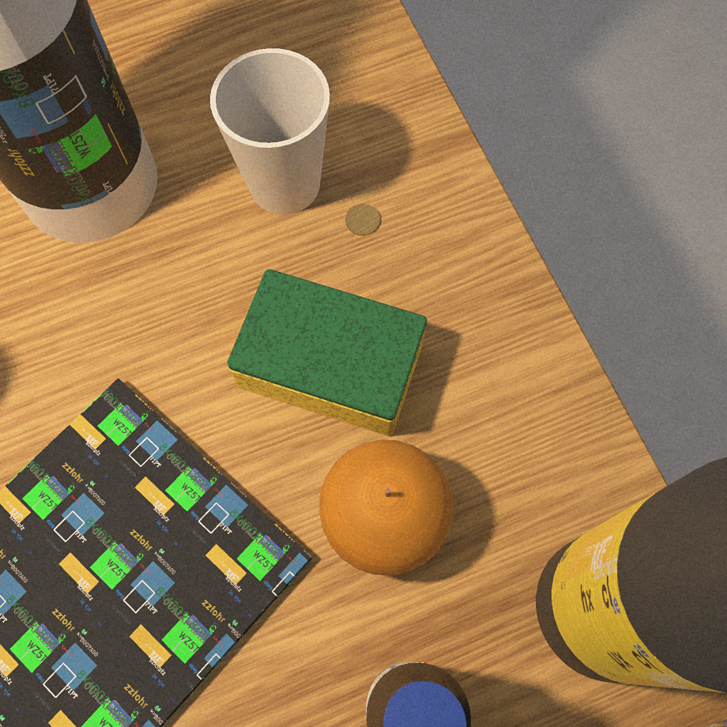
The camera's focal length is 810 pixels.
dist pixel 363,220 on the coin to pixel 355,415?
Straight line: 13.6 cm.
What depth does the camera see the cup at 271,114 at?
49.7 cm or so.
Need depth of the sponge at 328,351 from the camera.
Roughly 44.4 cm from the viewpoint.
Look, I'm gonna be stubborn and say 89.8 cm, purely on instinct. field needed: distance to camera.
44.4 cm.
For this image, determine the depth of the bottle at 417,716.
I'd say 29.7 cm.
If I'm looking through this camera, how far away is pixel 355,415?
Close to 44.8 cm.
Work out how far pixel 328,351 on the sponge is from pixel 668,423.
90.2 cm
